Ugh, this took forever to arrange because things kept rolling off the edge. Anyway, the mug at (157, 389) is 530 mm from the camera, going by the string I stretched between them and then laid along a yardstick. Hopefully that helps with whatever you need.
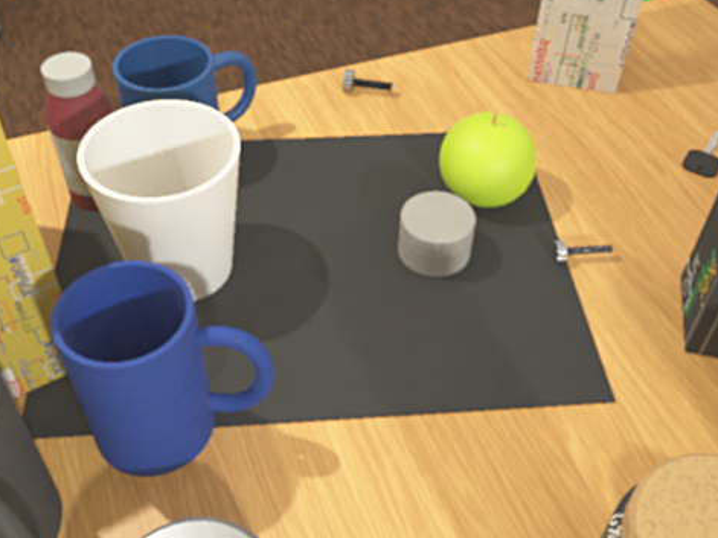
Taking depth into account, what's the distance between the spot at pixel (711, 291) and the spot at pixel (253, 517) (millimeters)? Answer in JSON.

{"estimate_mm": 380}

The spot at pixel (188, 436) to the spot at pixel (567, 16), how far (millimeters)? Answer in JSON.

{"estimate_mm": 587}

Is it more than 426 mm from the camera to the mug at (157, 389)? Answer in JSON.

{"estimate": true}

